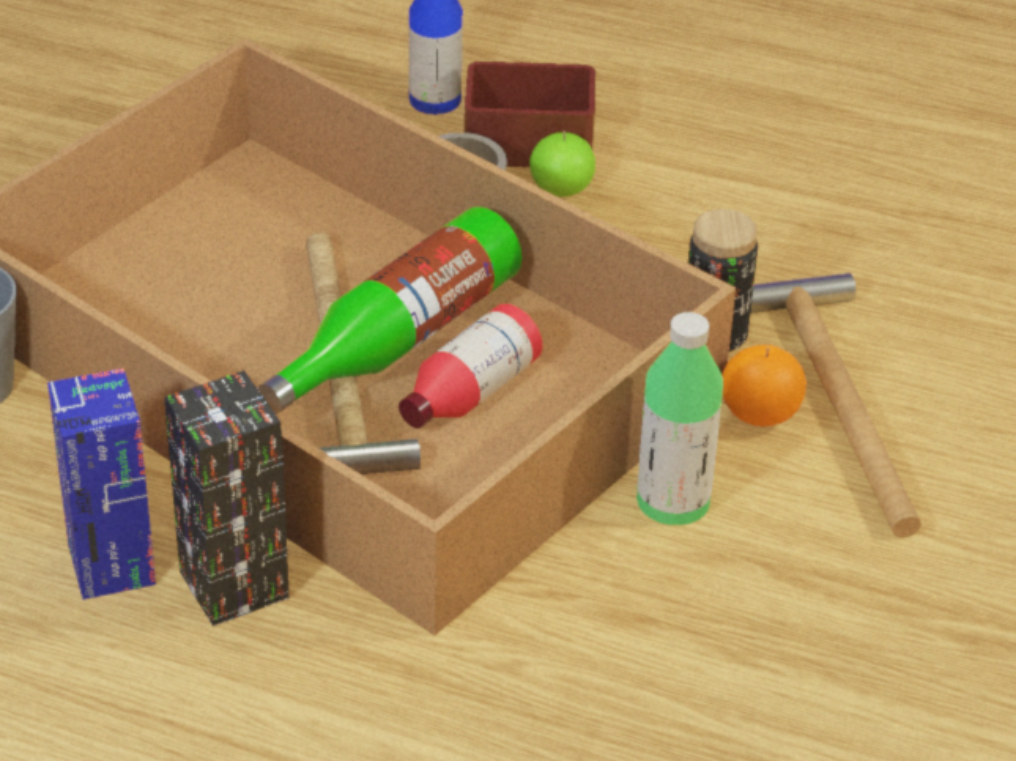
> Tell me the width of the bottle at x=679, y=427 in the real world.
About 0.06 m.
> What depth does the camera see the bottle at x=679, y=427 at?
About 2.01 m.
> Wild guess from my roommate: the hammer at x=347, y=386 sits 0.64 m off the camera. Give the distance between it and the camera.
About 2.19 m.
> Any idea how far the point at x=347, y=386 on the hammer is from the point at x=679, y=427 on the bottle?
About 0.32 m.
